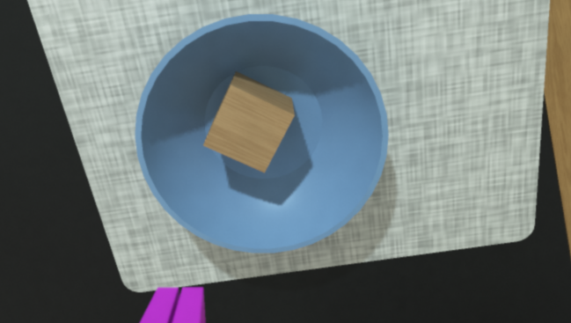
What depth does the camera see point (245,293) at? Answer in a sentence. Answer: That's 0.31 metres.
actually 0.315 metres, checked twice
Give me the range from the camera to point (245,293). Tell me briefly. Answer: 0.315 metres.
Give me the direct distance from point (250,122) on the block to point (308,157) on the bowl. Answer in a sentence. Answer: I get 0.057 metres.
